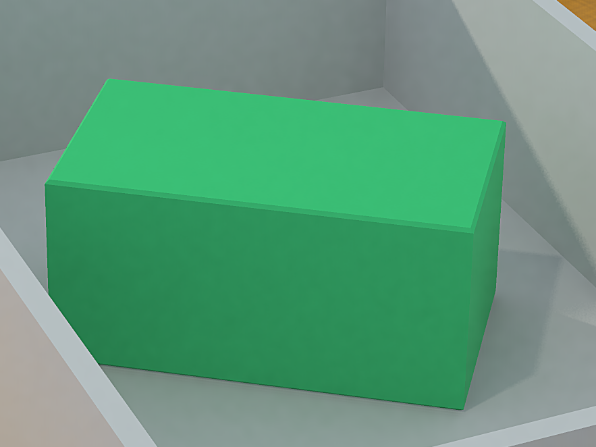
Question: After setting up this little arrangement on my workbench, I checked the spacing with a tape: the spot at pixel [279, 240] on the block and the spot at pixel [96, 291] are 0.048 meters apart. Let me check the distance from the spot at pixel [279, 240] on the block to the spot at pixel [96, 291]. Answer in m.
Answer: 0.048 meters

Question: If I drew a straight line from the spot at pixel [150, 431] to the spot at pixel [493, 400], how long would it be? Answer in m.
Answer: Around 0.081 meters

